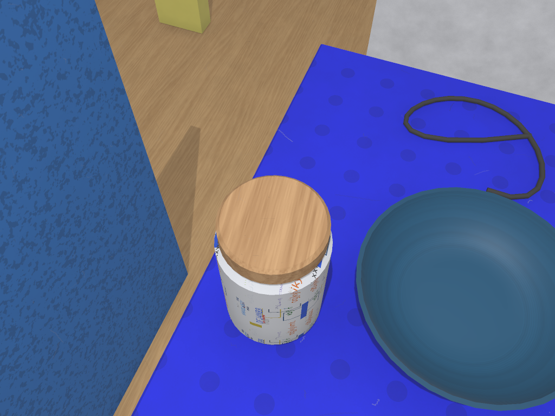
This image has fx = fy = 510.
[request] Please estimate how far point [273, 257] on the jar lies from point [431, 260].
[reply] Just about 15.6 centimeters.
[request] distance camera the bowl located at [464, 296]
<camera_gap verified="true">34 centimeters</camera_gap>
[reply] Using the given value, 34 centimeters.
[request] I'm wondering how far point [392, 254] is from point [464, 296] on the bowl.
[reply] Straight line: 5.4 centimeters.
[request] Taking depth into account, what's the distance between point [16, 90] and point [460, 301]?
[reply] I get 44.3 centimeters.
